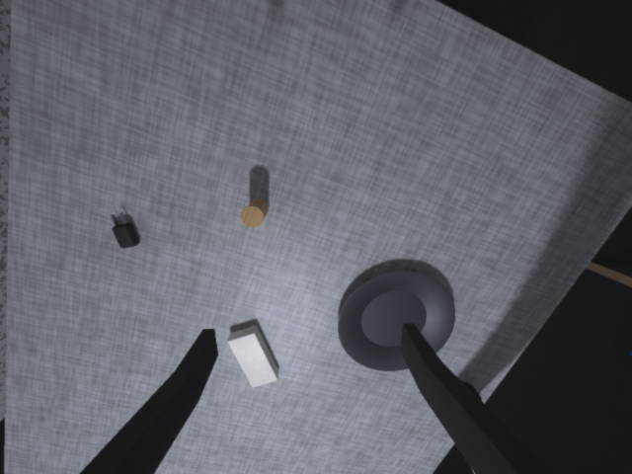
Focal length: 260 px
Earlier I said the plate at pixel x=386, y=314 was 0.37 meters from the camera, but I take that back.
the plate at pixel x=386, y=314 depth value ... 0.43 meters.
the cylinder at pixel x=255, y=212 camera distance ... 0.32 meters.
